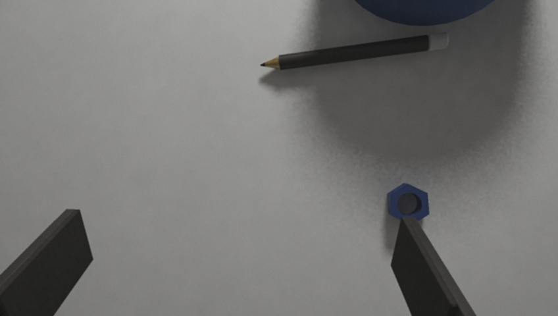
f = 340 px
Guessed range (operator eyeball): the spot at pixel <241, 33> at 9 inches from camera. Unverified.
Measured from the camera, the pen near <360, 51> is 7.4 inches away.
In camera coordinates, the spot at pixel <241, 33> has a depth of 8.1 inches.
